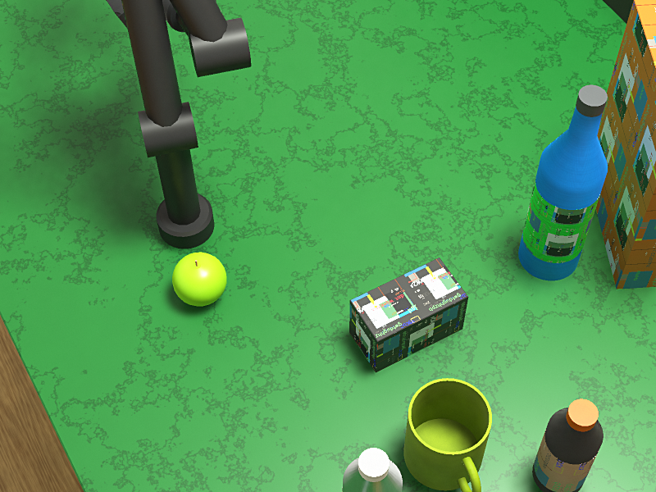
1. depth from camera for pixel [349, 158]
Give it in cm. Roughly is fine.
151
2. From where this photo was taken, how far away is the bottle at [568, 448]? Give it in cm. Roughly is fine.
115
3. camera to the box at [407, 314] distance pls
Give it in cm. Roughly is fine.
128
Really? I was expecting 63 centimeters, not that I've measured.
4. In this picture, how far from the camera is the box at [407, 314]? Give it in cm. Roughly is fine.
128
